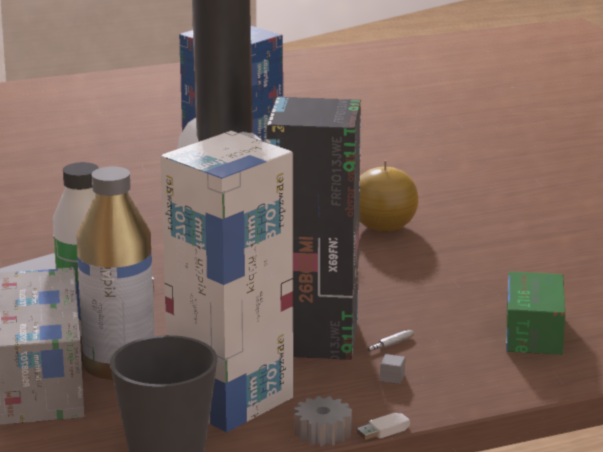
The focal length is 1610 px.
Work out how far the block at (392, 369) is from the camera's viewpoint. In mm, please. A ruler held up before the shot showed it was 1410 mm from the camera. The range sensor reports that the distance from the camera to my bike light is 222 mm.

1410 mm

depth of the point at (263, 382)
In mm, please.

1357 mm

